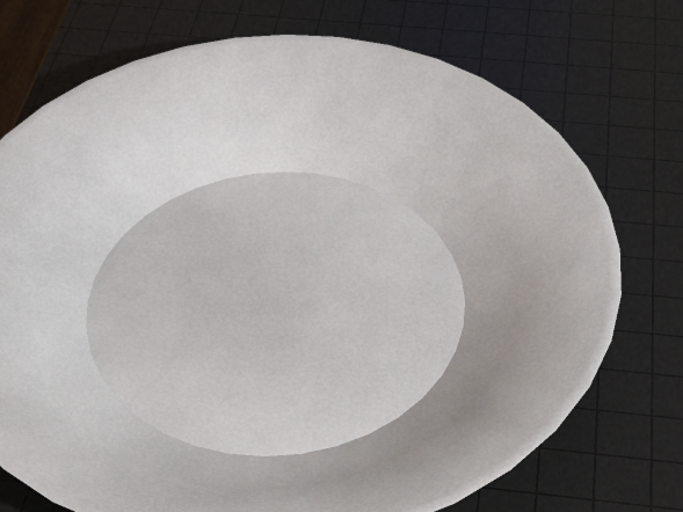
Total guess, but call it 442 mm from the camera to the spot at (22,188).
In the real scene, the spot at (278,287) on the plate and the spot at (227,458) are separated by 57 mm, point to point.
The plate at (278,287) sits 396 mm from the camera.
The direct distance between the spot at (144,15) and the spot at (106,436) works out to 179 mm.
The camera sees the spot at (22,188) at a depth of 405 mm.
